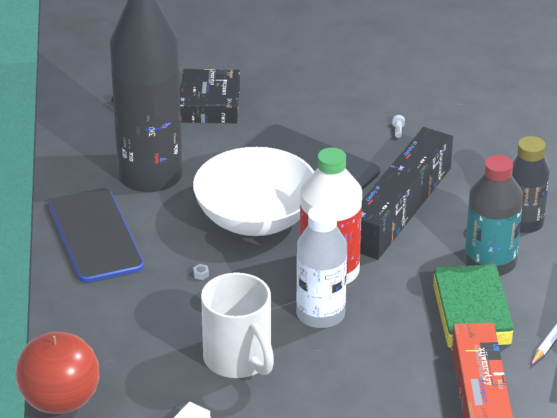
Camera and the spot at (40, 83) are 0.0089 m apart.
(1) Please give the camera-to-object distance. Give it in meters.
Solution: About 2.45 m, going by the photo. Is 0.0089 m a typo?
